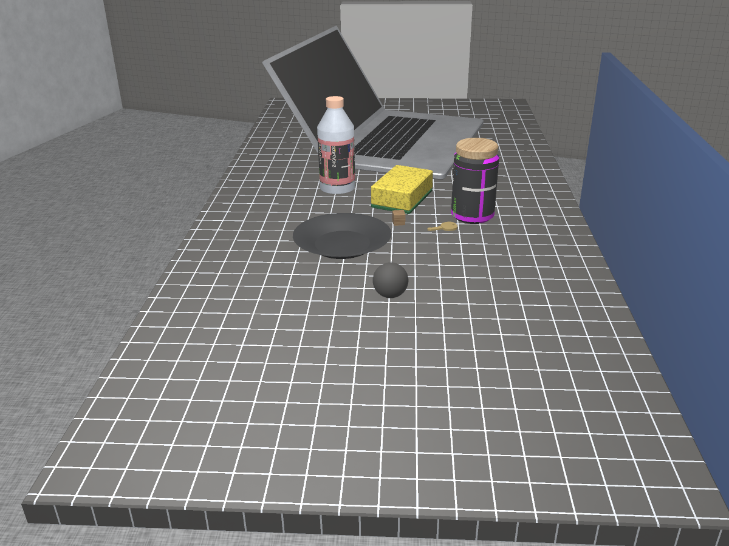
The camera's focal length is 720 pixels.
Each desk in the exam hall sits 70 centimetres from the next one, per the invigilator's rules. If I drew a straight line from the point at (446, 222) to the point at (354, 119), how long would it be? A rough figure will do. I'd say 49 centimetres.
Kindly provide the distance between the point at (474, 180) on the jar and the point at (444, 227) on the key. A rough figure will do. ~9 centimetres
